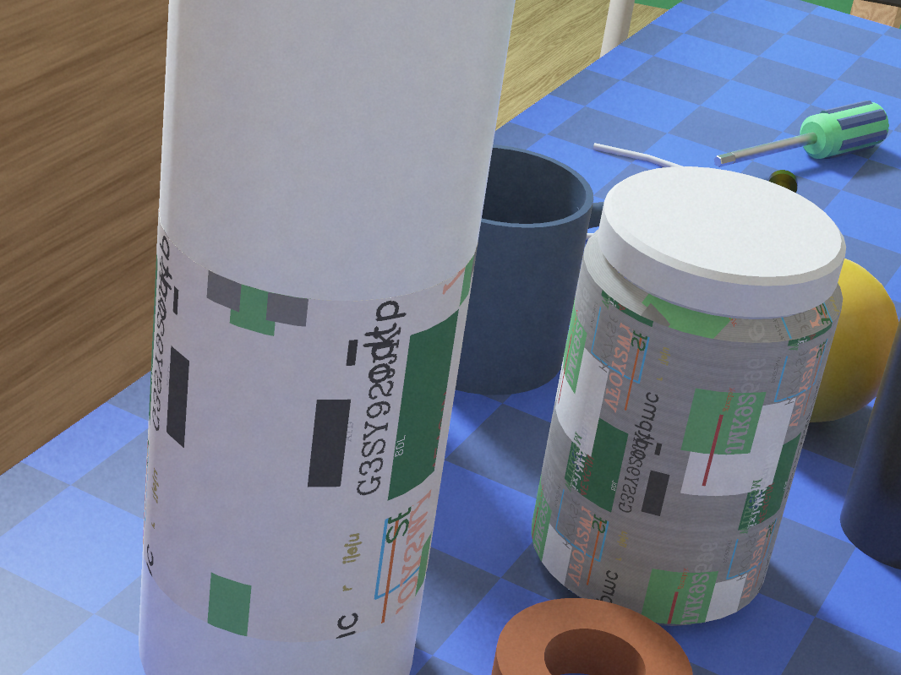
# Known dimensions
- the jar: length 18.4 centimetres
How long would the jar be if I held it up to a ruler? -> It's 18.4 centimetres long.
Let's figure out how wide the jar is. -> 10 centimetres
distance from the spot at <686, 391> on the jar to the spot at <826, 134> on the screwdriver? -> I get 52.9 centimetres.
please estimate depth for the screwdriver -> 114.8 centimetres.
